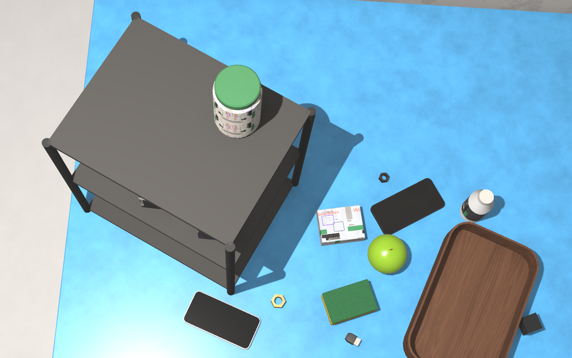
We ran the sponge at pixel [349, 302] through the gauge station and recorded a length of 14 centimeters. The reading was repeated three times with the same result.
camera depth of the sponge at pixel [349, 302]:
236 centimeters
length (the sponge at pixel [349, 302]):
14 centimeters
